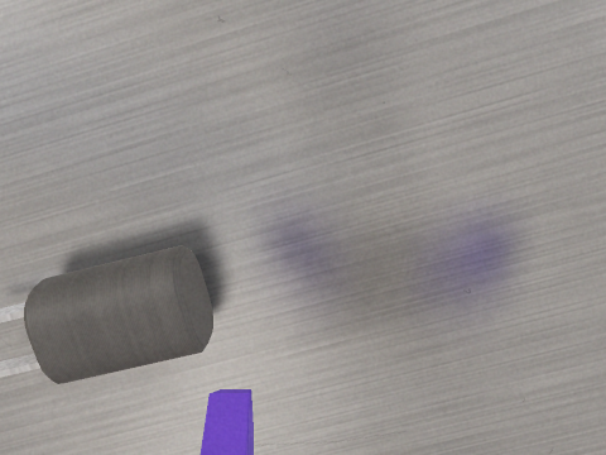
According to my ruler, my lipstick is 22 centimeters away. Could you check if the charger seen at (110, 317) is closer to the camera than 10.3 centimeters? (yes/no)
no
